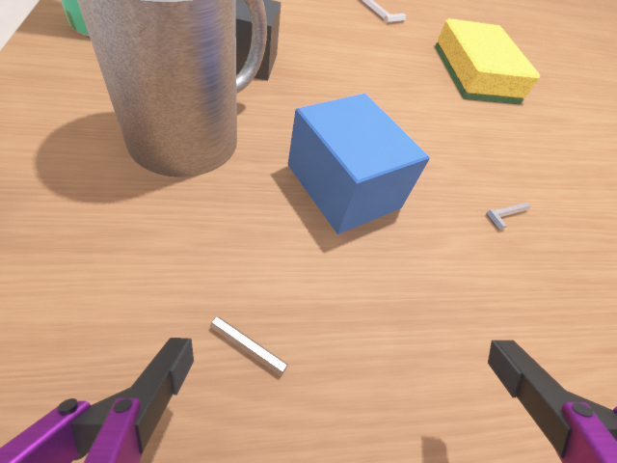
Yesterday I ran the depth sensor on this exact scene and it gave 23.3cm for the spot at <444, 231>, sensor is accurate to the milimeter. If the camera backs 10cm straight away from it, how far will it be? 33.3cm
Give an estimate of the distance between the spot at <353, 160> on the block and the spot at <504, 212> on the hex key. 12.7cm
